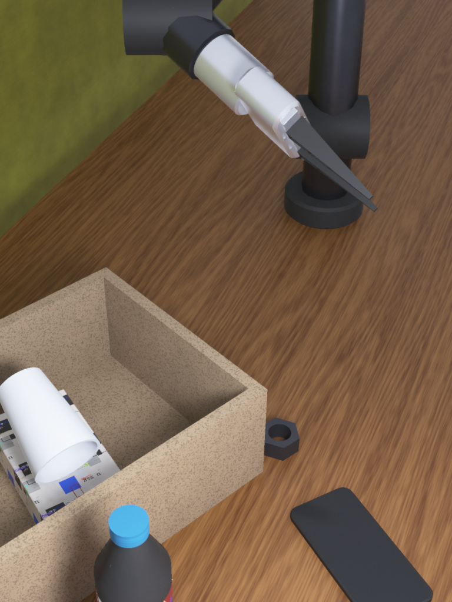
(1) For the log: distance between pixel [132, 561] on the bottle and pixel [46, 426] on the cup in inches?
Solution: 8.4 inches
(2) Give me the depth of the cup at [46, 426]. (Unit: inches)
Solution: 35 inches
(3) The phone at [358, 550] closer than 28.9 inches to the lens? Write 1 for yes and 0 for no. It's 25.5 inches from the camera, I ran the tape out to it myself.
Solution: 1
